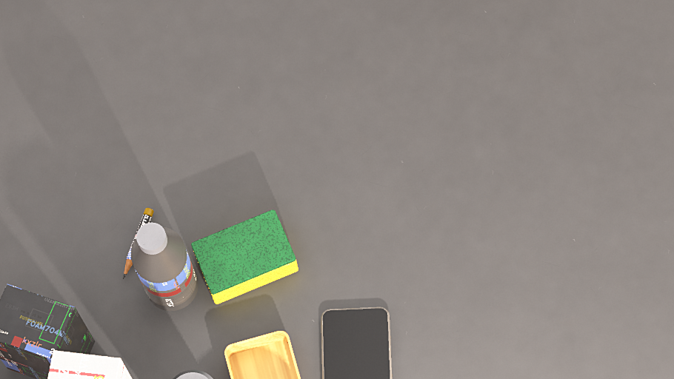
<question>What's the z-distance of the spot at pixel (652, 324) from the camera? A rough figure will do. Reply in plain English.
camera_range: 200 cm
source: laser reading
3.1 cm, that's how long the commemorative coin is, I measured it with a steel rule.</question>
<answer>The camera is 200 cm from the spot at pixel (652, 324).</answer>
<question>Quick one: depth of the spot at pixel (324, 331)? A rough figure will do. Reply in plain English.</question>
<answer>It's 201 cm away.</answer>
